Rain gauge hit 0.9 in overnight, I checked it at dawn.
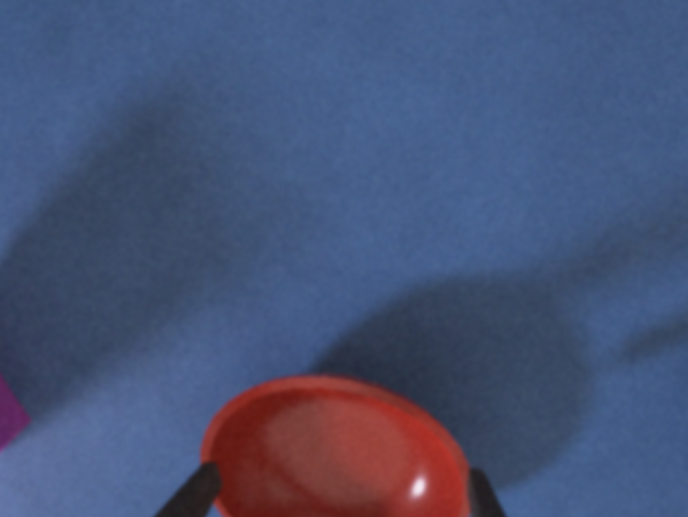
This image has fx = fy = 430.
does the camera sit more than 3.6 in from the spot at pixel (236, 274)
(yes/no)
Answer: Yes
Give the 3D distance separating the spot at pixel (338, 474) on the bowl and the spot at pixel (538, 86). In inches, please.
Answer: 5.3 in
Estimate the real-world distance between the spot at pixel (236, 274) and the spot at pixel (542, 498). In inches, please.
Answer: 5.2 in
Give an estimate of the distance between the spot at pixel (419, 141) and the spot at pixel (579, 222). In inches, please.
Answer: 1.9 in
